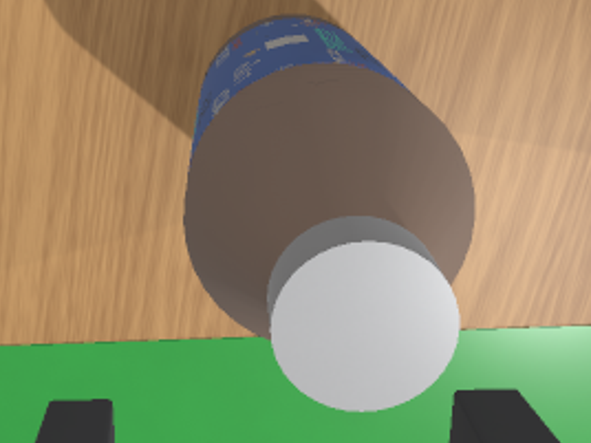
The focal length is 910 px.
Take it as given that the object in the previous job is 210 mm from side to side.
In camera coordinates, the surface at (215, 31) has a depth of 313 mm.
